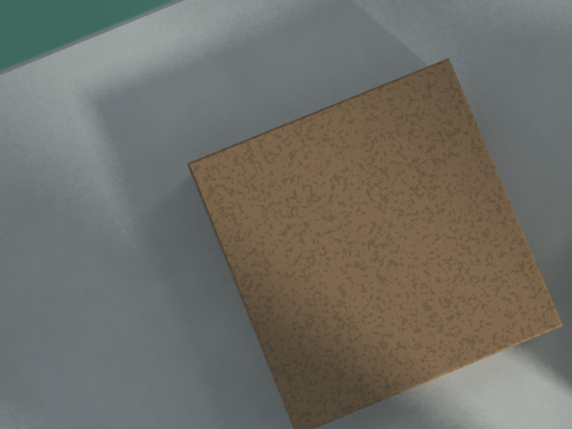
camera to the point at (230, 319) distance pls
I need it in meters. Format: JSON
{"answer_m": 0.289}
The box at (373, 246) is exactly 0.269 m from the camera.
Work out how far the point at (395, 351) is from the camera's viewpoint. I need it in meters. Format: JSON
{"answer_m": 0.267}
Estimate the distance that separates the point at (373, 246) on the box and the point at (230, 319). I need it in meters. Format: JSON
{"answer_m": 0.056}
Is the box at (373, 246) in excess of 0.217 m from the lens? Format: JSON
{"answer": true}
